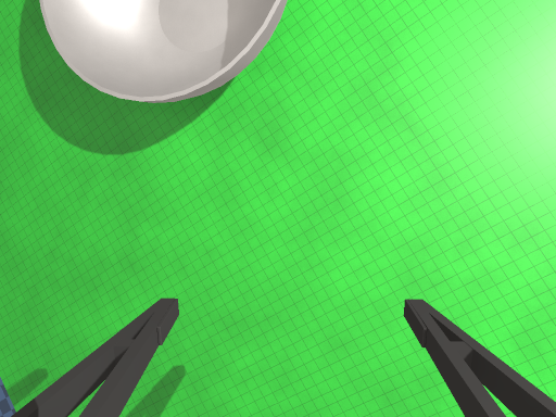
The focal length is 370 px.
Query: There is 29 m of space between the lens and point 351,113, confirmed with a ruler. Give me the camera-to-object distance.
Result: I think there's been a mix-up: it looks like 29 cm, not 29 m.
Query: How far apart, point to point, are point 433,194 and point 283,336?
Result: 16.2 cm
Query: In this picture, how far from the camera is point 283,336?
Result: 30.8 cm
